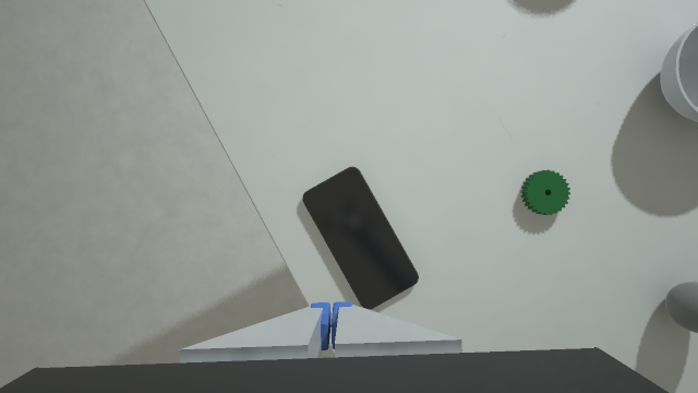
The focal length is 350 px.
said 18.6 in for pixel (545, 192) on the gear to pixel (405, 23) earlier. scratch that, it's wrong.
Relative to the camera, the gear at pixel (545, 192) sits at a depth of 16.8 in.
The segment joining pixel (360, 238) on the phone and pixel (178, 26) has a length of 13.4 in.
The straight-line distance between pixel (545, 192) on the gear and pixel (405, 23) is 10.5 in.
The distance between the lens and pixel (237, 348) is 3 in.
